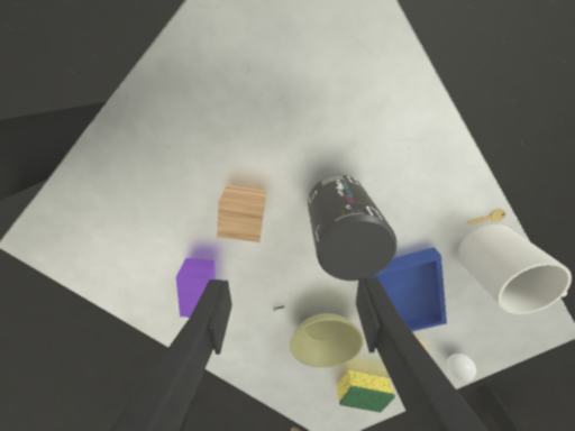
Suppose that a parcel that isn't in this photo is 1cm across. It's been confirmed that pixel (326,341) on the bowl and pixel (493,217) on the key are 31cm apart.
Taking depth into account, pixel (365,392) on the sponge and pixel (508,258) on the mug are 33cm apart.
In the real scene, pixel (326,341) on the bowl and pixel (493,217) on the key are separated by 31cm, point to point.
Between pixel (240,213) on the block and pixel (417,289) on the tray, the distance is 29cm.
